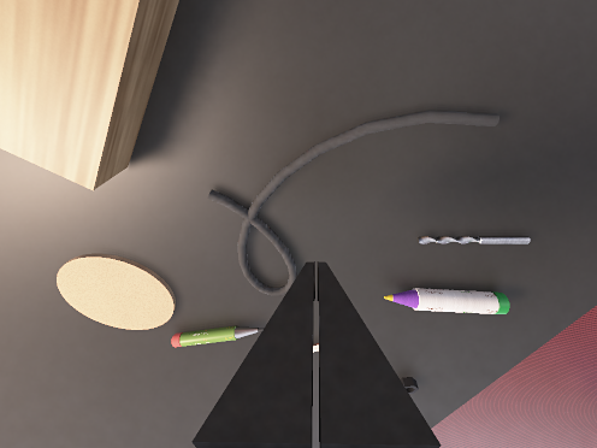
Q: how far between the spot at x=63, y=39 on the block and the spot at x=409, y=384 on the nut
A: 15.6 inches.
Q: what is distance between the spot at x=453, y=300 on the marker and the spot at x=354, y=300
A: 3.2 inches.
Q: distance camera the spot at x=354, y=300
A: 9.4 inches.
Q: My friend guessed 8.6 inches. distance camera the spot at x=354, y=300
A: 9.4 inches.
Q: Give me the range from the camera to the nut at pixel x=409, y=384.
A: 12.1 inches.
